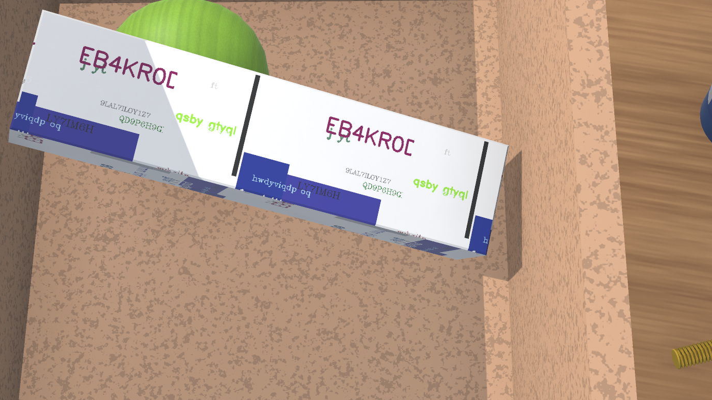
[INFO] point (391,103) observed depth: 0.63 m.
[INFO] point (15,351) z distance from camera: 0.58 m.
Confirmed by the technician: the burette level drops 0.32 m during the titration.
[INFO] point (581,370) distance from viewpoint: 0.38 m.
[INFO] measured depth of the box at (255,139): 0.5 m.
